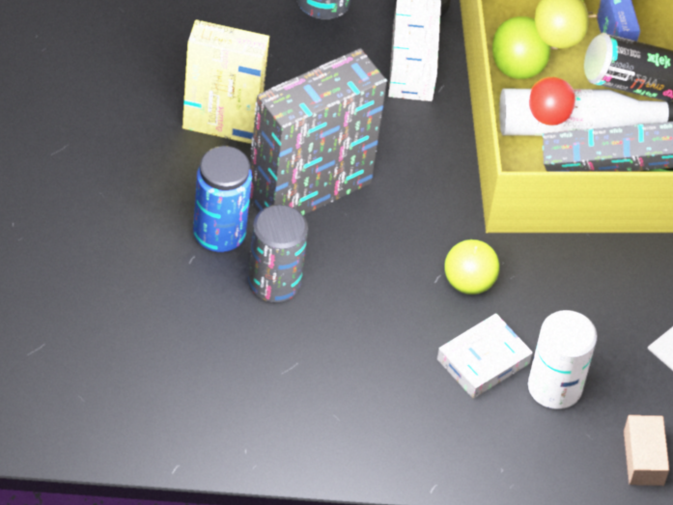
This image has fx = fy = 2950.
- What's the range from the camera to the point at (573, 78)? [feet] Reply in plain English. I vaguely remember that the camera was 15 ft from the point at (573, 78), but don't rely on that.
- Depth: 12.8 ft.
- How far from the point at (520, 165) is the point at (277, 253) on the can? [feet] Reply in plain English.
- About 1.3 ft.
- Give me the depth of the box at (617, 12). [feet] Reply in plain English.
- The depth is 12.7 ft.
